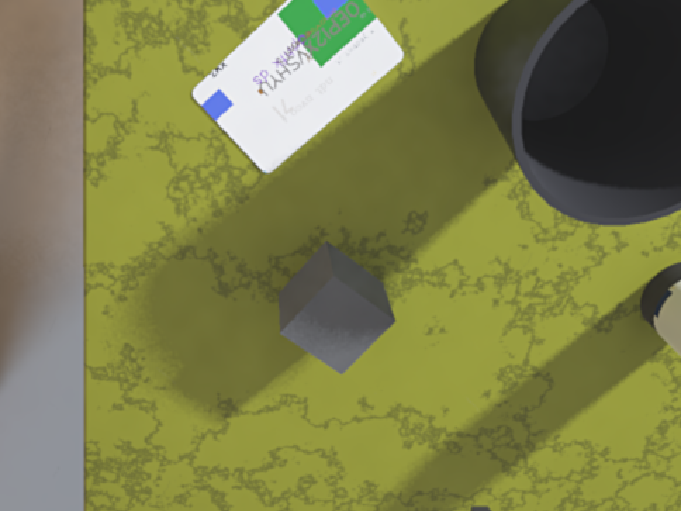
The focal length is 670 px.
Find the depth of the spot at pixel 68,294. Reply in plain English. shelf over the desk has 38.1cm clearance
The camera is separated from the spot at pixel 68,294 by 100.5cm.
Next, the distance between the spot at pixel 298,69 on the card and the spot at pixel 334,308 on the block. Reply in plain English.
The straight-line distance between the spot at pixel 298,69 on the card and the spot at pixel 334,308 on the block is 11.3cm.
